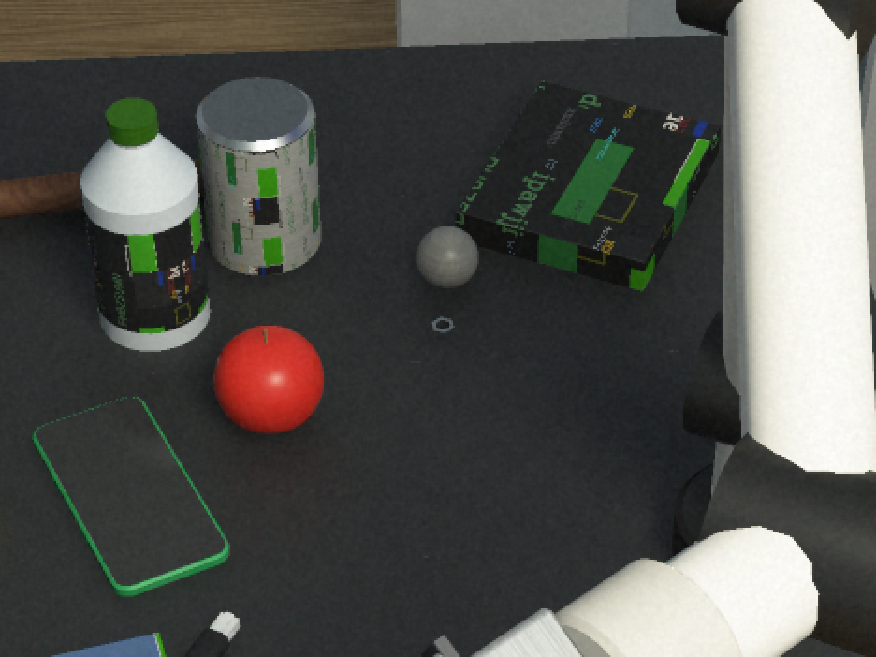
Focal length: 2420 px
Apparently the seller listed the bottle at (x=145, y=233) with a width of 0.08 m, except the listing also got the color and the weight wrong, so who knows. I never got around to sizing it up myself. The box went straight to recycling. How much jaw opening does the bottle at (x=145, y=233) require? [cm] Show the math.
Distance from the camera ≈ 146.4 cm
Endpoints: (89, 231), (200, 216)
Span in pixels = √((200 − 89)² + (231 − 216)²) = 112 px
Real span = distance from the camera × span in pixels ÷ focal length = 146.4 × 112 ÷ 2420 = 6.8 cm
